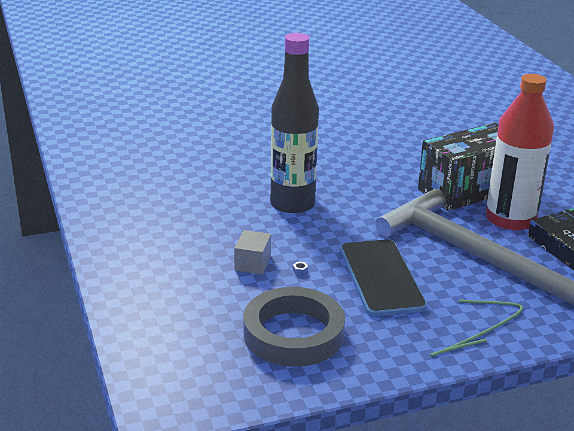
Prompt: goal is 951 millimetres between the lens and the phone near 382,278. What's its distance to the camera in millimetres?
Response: 1121 millimetres

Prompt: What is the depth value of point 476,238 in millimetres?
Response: 1169 millimetres

